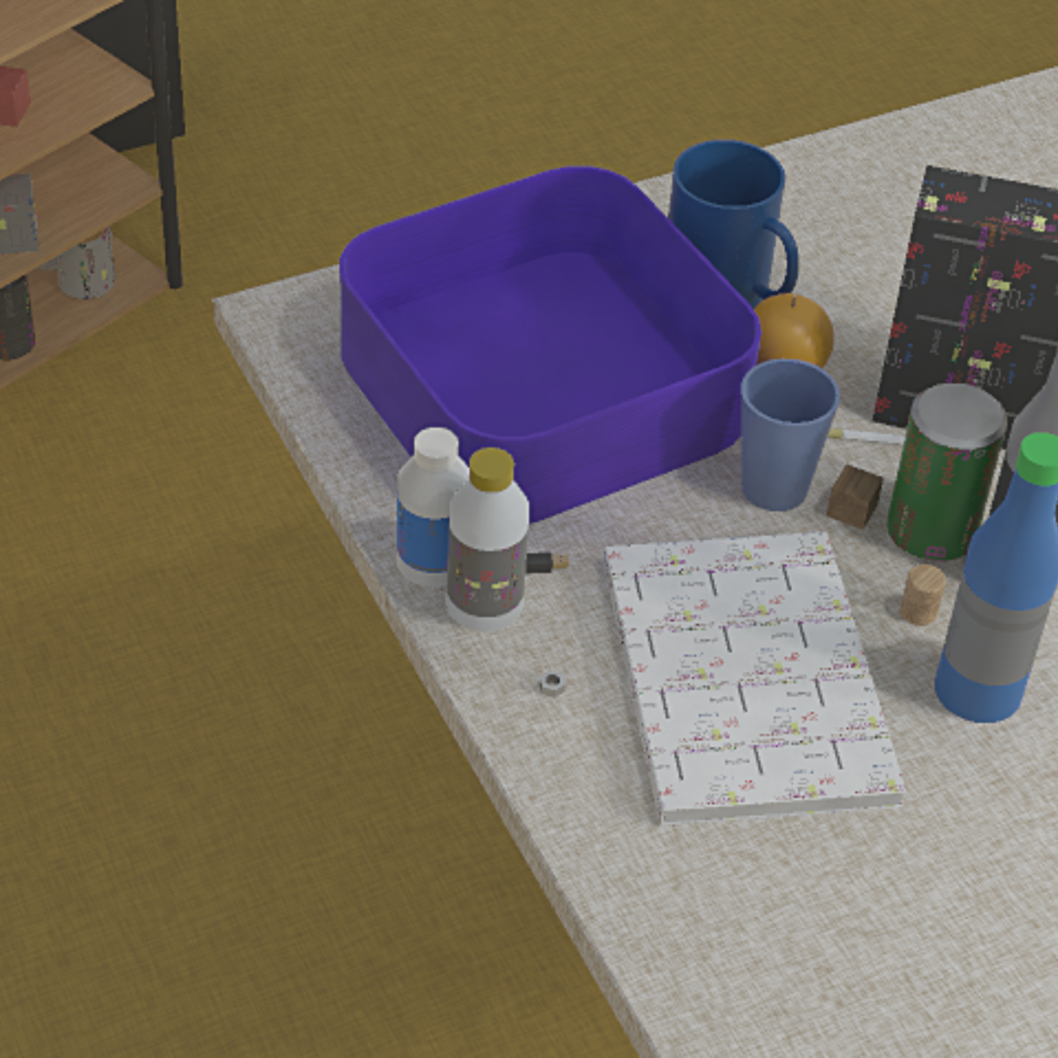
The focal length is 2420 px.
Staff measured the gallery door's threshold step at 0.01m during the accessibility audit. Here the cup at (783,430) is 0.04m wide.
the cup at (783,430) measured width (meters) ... 0.04
